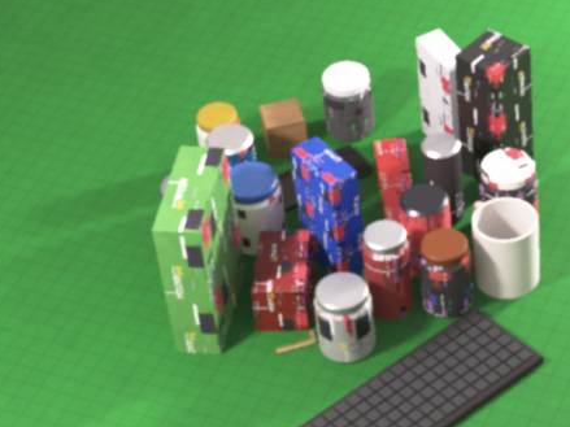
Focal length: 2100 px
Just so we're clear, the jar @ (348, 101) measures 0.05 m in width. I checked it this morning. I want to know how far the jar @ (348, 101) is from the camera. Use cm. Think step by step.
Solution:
Actual size ~ 5.0 cm (given)
Edges: (323, 104), (372, 99)
Apparent size = sqrt((372 - 323)**2 + (104 - 99)**2) = 49 px
Depth = focal length * actual size / apparent size = 2100 * 5.0 / 49 = 214.3 cm
